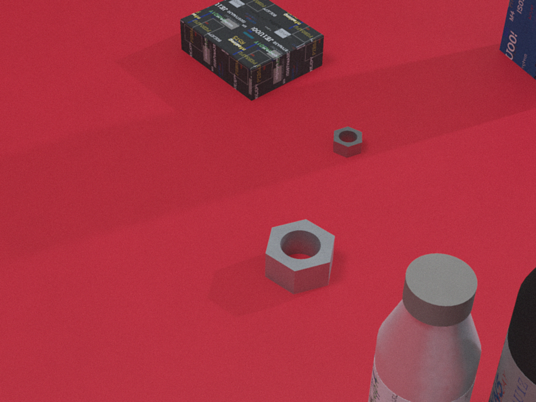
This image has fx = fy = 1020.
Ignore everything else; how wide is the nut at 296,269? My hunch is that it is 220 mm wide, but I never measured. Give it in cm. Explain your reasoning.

Distance ≈ 60.2 cm
Edge pixels: (265, 253), (332, 259)
Apparent span = √((332 - 265)² + (259 - 253)²) = 67 px
True span = distance · apparent span / focal length = 60.2 · 67 / 1020 = 4.0 cm
